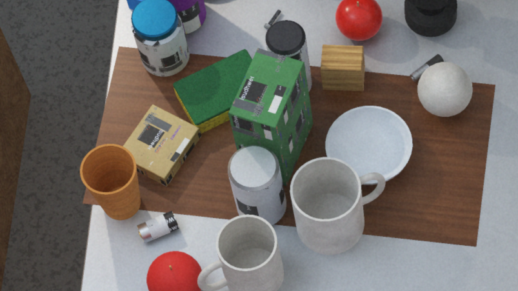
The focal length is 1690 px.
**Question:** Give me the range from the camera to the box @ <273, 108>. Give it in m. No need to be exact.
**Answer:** It's about 2.1 meters away.

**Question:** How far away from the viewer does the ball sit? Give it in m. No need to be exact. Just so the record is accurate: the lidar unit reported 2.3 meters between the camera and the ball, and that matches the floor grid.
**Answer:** 2.3 meters, as you mentioned.

